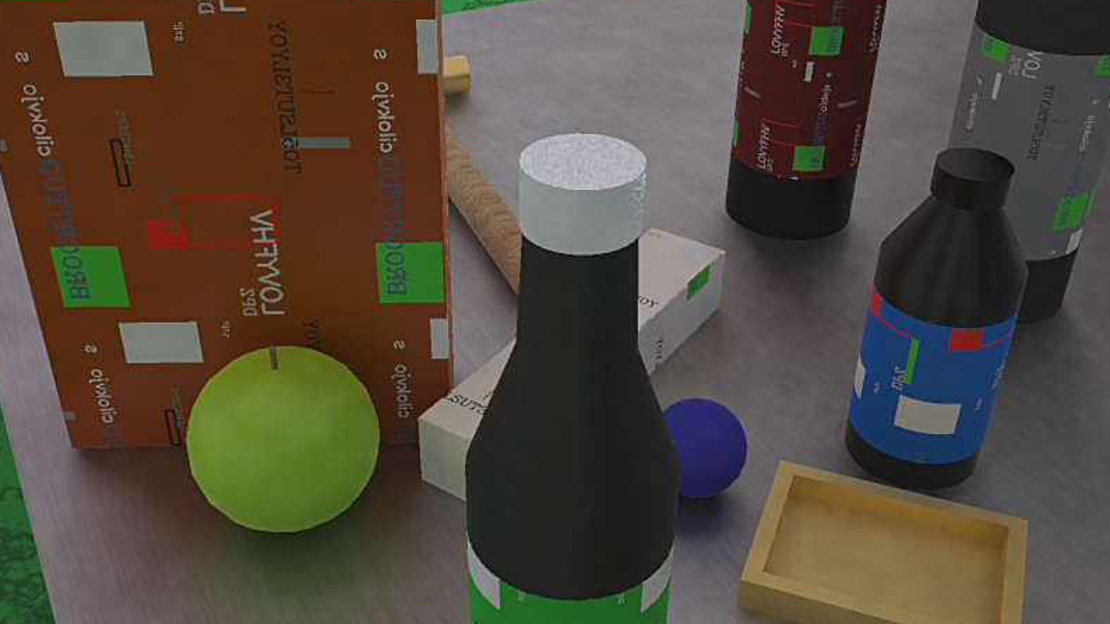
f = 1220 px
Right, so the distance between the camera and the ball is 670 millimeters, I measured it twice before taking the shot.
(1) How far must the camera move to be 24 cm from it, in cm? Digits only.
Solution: 43
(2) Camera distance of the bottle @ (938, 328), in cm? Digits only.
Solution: 65.1
